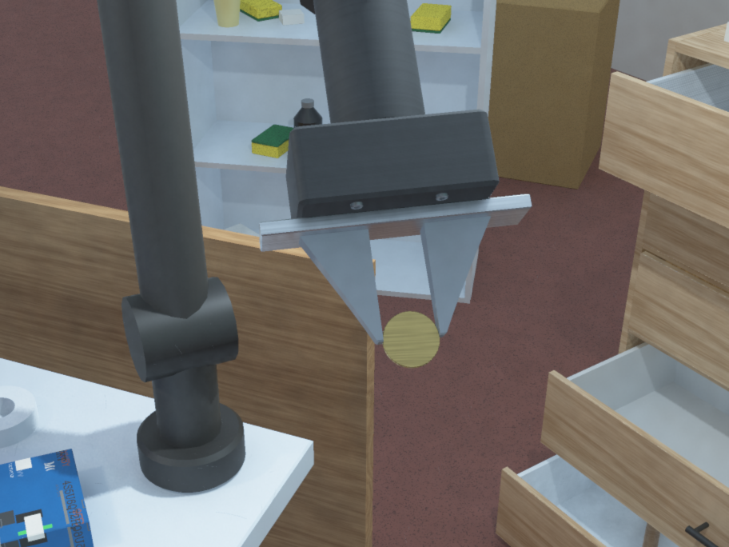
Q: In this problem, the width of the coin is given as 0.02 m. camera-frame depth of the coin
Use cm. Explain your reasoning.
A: True span ≈ 2.0 cm (your figure)
Edge pixels: (384, 339), (439, 339)
Span in pixels = 439 − 384 = 55 px
Focal length ≈ 1050 px
Distance = focal length × true span / span in pixels = 1050 × 2.0 / 55 = 38.2 cm
